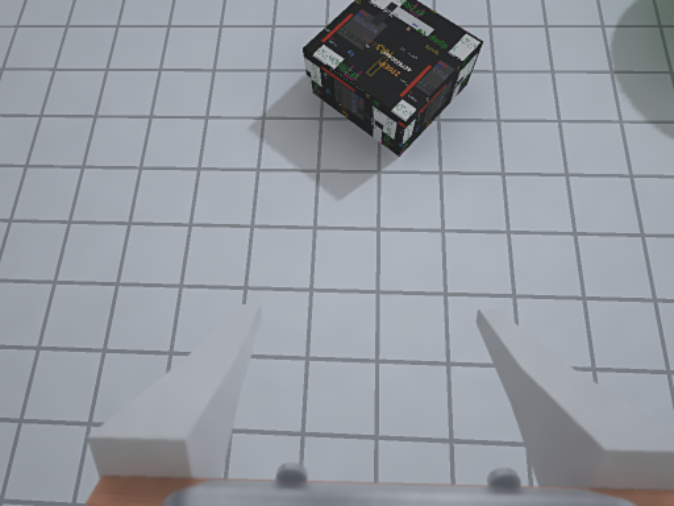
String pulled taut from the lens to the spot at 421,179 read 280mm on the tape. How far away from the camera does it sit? 280mm
